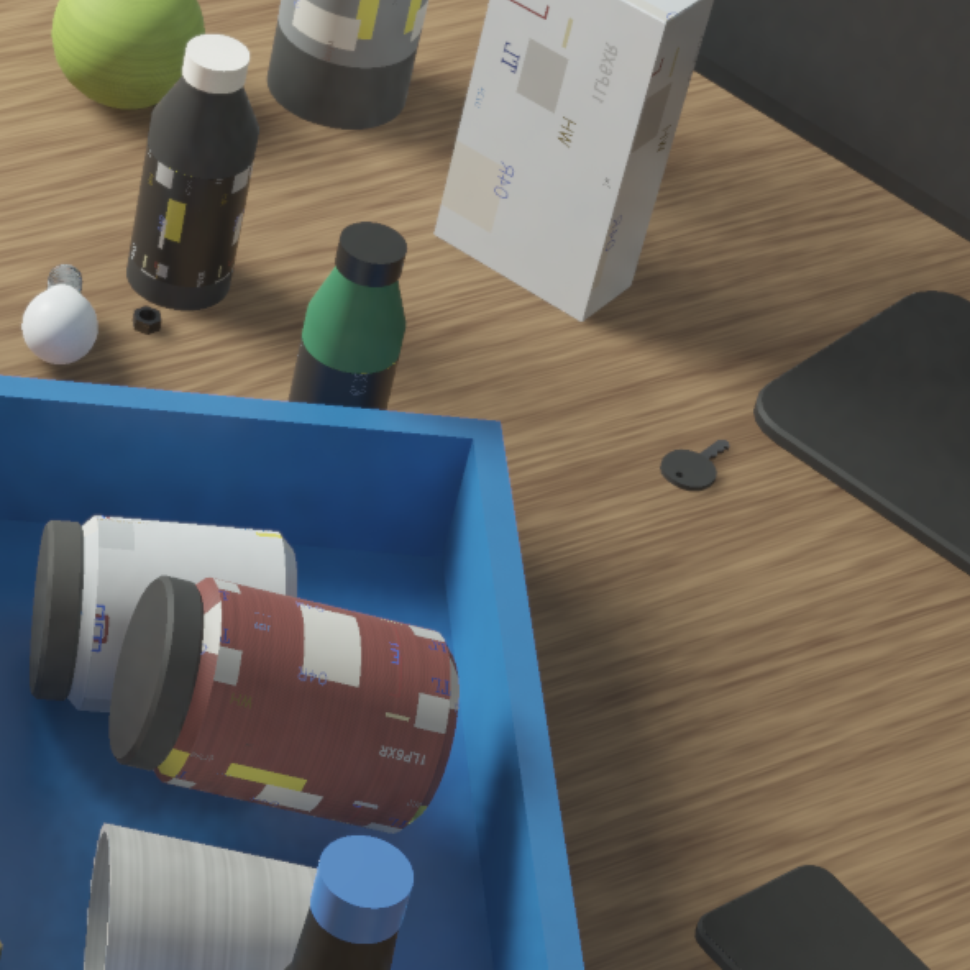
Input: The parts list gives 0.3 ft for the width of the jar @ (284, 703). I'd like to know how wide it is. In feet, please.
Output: 0.3
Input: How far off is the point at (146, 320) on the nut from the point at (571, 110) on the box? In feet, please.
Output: 0.9
